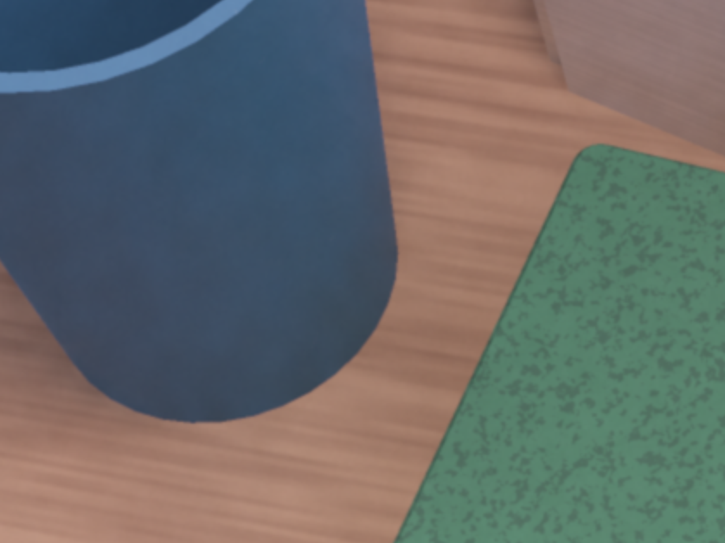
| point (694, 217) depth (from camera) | 63.5 centimeters |
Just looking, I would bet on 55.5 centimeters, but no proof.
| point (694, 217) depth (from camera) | 63.5 centimeters |
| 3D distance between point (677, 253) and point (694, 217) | 0.6 centimeters |
